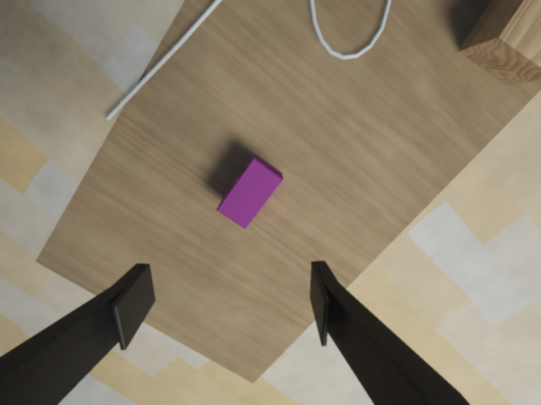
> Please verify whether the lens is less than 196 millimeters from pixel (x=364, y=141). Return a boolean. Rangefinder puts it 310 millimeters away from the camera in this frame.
false
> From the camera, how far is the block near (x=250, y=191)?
285 millimeters
